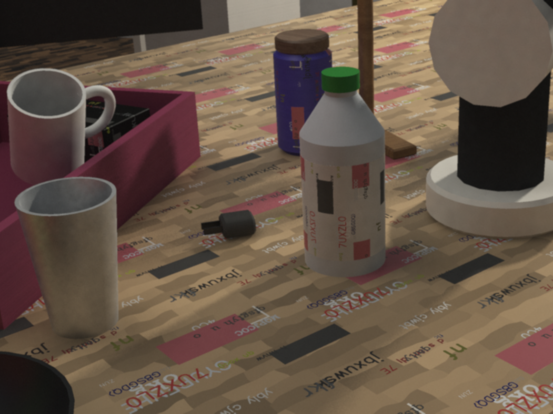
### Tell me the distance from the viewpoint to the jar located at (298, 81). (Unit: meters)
0.995

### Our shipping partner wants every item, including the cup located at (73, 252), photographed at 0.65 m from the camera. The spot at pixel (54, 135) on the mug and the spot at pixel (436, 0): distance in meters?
1.086

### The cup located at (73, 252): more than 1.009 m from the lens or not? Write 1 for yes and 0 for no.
0

